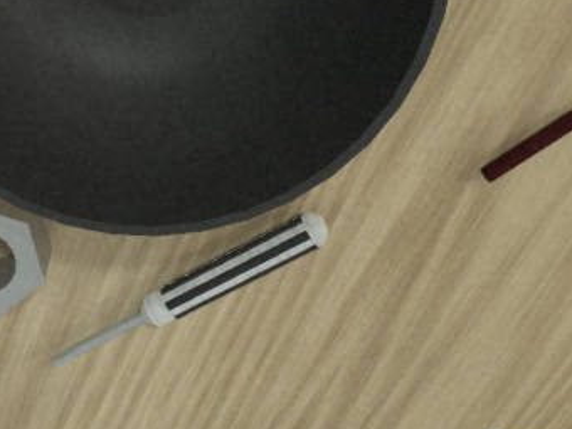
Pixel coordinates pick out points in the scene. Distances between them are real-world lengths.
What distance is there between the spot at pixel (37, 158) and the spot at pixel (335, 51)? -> I get 3.3 inches.
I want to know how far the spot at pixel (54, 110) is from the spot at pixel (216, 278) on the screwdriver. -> About 3.2 inches, straight-line.
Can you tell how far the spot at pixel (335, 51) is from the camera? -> About 9.8 inches.
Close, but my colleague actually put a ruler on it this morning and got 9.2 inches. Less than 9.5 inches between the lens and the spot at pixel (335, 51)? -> Yes
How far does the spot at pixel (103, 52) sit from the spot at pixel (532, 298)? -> 6.2 inches
